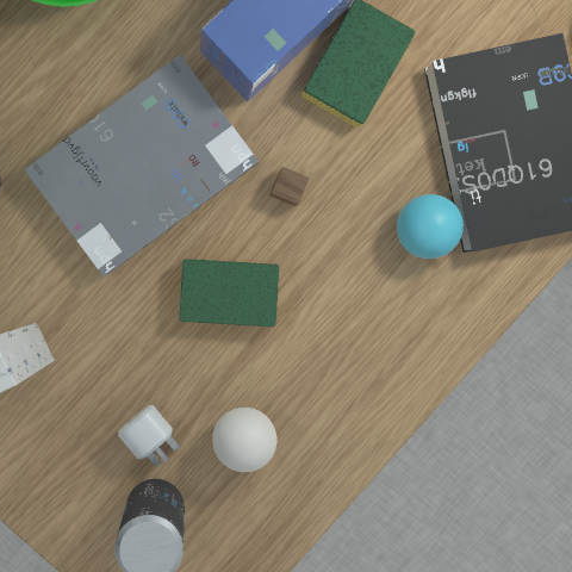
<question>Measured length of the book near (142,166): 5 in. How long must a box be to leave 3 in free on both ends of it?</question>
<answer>11 in</answer>
